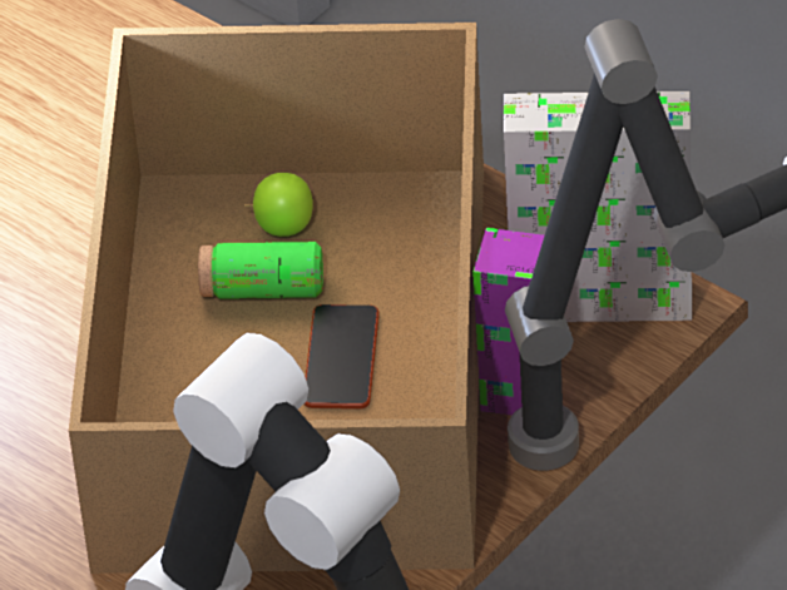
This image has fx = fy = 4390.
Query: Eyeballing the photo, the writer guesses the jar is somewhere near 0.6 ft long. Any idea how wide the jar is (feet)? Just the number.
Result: 0.2
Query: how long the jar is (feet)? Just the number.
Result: 0.4
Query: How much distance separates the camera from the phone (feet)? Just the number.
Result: 15.6
